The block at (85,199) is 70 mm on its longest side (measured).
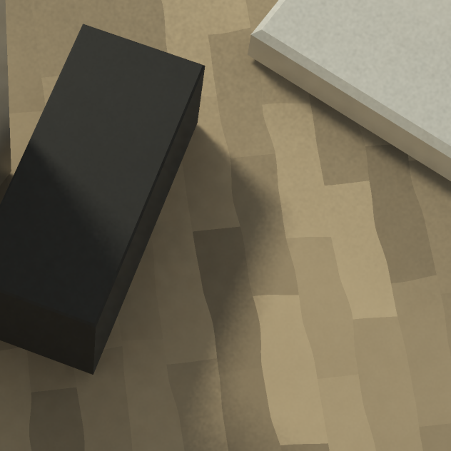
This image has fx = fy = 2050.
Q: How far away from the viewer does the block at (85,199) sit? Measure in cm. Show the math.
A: Actual span ≈ 7.0 cm, as given
Edge pixels: (21, 347), (146, 45)
Span in the image = sqrt((146 - 21)^2 + (347 - 45)^2) = 327 px
Distance = focal length * actual span / span in the image = 2050 * 7.0 / 327 = 43.9 cm
